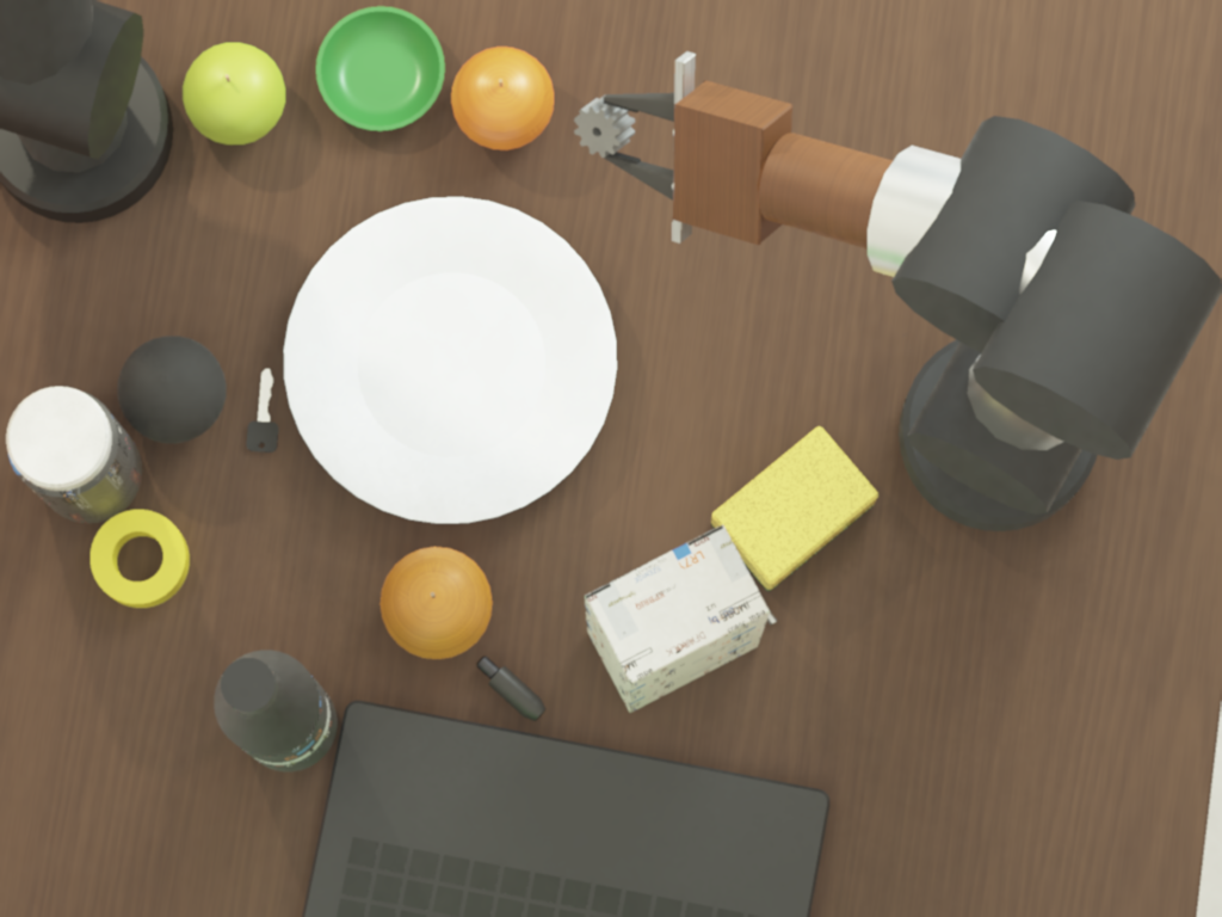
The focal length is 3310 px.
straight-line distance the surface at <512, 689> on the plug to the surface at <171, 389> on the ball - 0.28 m
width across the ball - 0.07 m
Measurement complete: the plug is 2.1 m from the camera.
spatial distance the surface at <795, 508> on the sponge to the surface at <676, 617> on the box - 0.18 m
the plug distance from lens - 2.1 m
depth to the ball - 2.08 m
